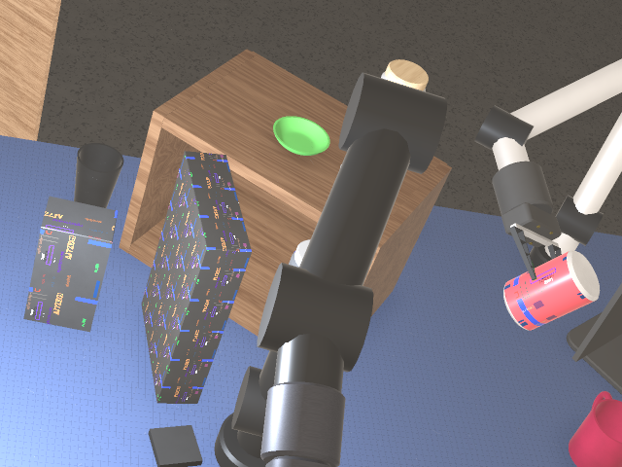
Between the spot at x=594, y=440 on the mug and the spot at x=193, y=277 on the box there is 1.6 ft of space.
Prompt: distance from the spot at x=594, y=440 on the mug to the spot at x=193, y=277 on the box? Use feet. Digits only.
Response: 1.6

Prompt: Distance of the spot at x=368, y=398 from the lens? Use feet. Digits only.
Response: 4

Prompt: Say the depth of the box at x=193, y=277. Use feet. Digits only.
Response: 3.4

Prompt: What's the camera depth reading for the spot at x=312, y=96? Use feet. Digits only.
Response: 4.1

